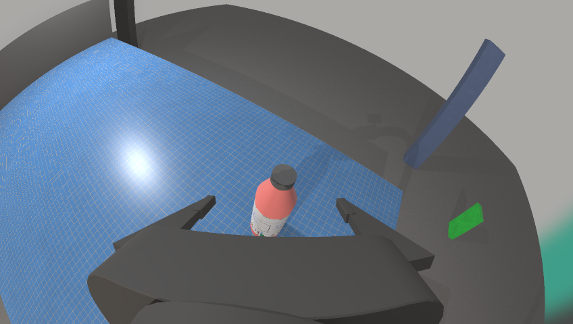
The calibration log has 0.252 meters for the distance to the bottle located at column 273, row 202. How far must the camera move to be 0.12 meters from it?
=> 0.132 meters.
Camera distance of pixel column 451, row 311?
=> 0.786 meters.
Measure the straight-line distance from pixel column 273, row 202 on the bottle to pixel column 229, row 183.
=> 0.185 meters.
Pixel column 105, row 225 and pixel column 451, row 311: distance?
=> 1.769 meters.
